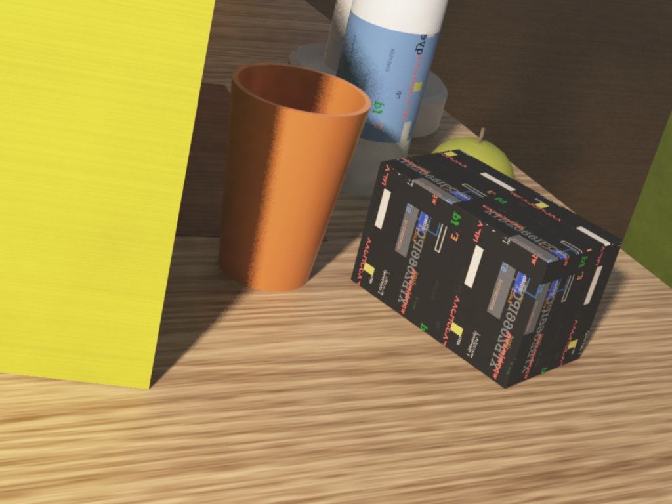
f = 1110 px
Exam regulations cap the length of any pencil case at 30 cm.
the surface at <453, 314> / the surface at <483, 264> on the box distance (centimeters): 3.6
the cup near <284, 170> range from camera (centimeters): 56.3
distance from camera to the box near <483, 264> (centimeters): 56.2
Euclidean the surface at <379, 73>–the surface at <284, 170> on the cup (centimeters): 17.2
